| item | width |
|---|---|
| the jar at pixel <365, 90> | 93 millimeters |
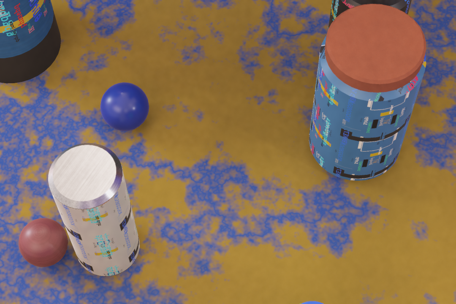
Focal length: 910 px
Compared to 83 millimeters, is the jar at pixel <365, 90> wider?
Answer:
Yes.
